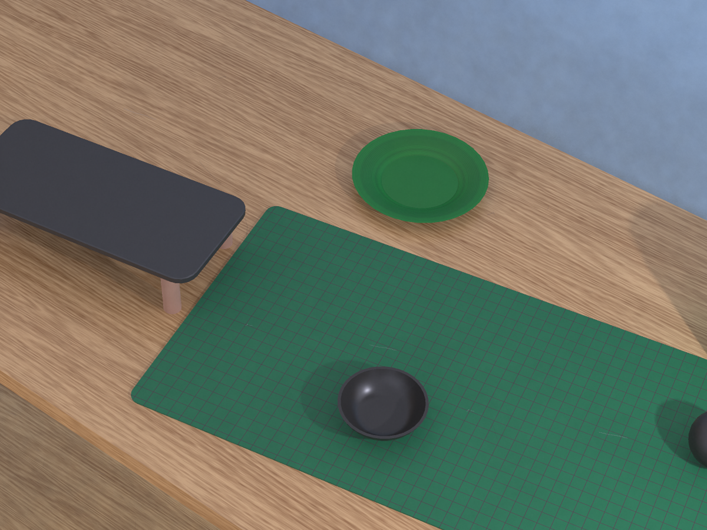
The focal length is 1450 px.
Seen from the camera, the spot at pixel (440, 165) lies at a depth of 5.4 feet.
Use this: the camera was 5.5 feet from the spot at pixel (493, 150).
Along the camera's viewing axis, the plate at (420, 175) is 5.4 feet out.
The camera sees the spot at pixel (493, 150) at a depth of 5.5 feet.
